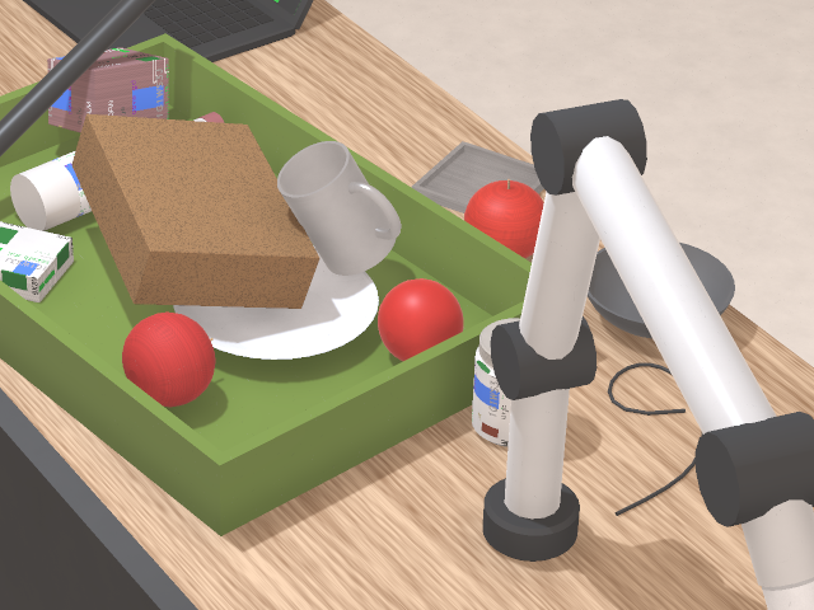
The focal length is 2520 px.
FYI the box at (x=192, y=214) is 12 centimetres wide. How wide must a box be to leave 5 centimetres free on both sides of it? 22 centimetres
